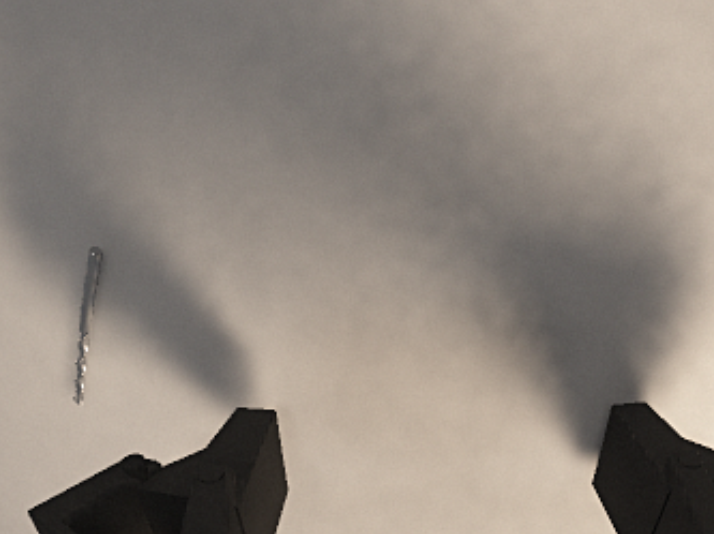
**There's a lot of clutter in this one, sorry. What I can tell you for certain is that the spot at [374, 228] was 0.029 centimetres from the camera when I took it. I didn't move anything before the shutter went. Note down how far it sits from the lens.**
Roughly 8.5 centimetres. The 0.029 centimetres figure must have the wrong number or unit.

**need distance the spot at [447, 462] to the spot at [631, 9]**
10.3 centimetres

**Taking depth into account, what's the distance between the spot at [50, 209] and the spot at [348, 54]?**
8 centimetres

